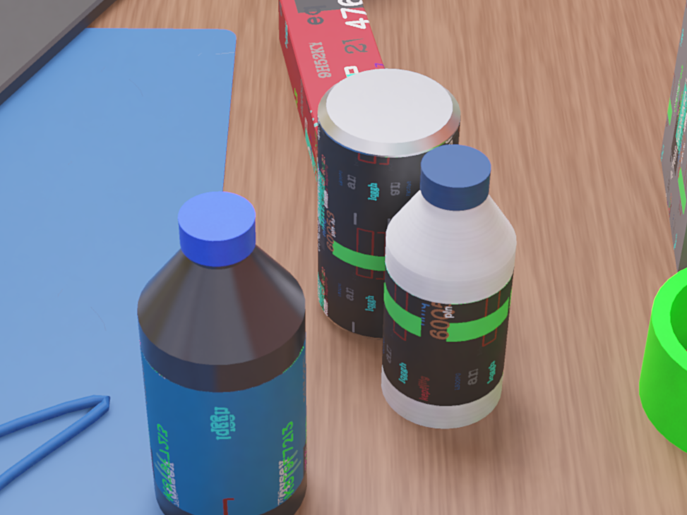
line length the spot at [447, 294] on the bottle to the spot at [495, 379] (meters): 0.07
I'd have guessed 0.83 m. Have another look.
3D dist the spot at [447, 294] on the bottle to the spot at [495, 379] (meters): 0.07
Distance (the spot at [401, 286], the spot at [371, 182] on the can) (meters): 0.05
